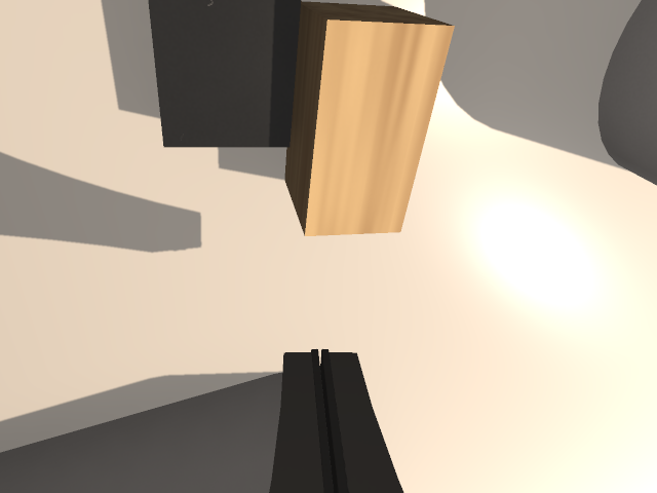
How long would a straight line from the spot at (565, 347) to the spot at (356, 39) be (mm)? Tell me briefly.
Estimated: 210 millimeters.
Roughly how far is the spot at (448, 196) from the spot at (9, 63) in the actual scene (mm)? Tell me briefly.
roughly 136 millimeters
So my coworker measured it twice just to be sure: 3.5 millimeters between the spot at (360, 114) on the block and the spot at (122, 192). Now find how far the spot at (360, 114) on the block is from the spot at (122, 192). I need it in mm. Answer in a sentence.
Roughly 76 millimeters. The 3.5 millimeters figure must have the wrong number or unit.
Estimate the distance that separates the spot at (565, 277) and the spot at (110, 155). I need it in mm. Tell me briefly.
roughly 190 millimeters
